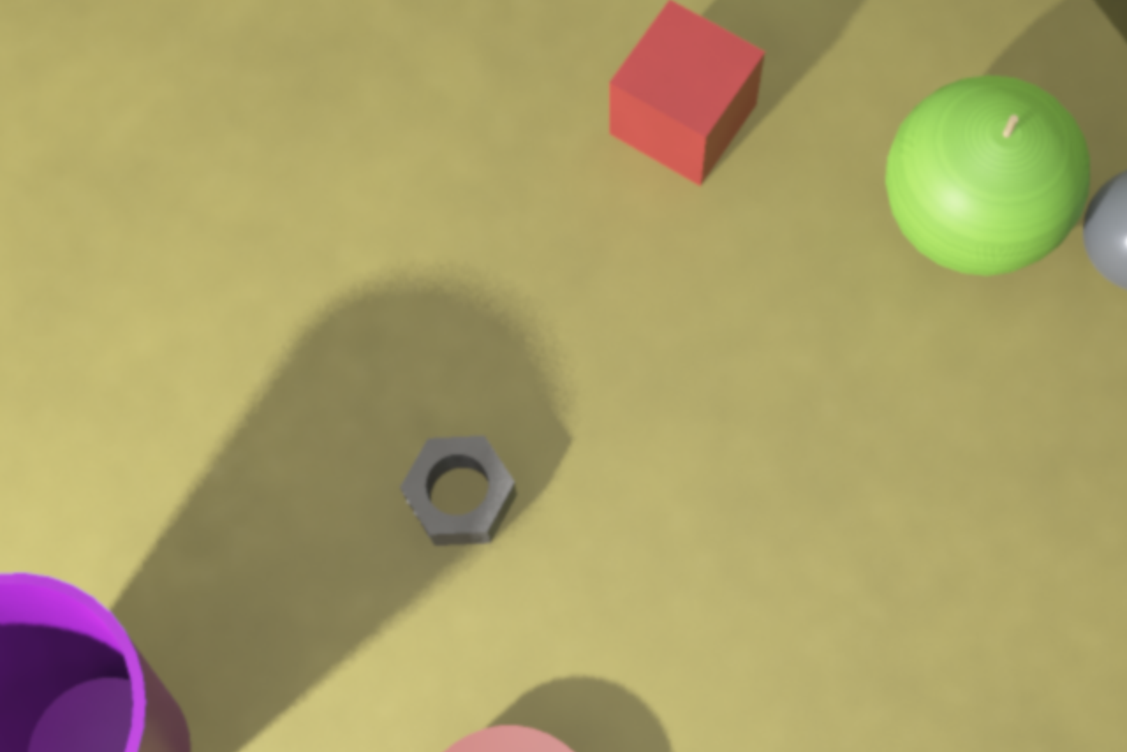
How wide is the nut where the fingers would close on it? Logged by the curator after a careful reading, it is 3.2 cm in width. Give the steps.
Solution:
Real size ≈ 3.2 cm (as stated)
There's nothing to calculate: the width is 3.2 cm.
